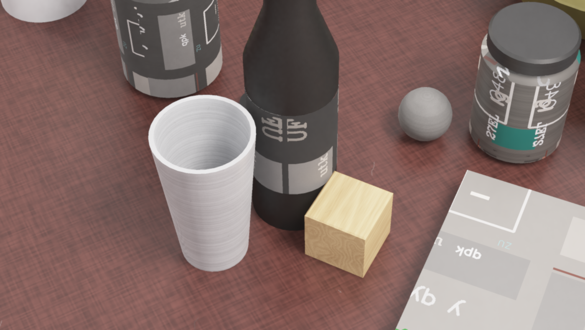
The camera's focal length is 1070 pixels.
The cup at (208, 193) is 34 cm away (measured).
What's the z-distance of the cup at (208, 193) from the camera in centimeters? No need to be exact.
34
